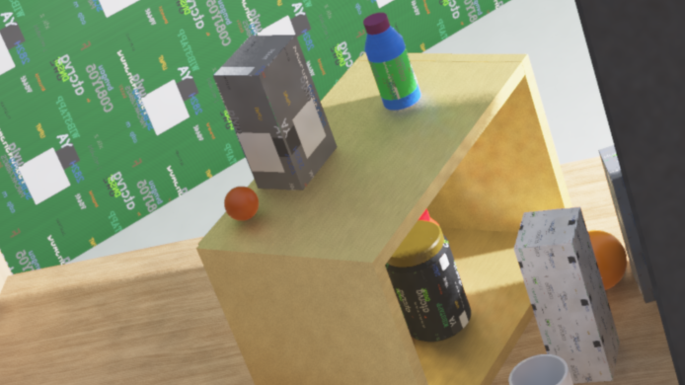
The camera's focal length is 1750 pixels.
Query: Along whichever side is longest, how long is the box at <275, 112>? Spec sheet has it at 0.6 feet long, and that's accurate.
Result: 0.6 feet
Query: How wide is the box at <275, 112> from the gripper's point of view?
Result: 0.3 feet
